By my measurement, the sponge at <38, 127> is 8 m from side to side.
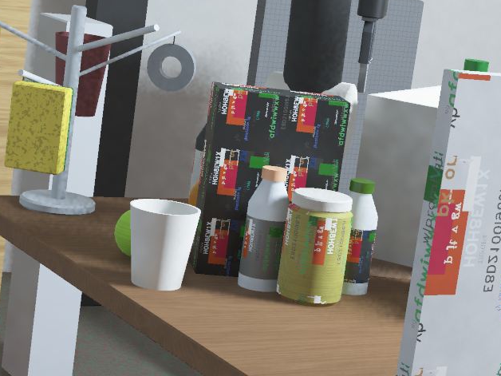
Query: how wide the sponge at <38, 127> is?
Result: About 8 cm, going by the photo. Is 8 m a typo?
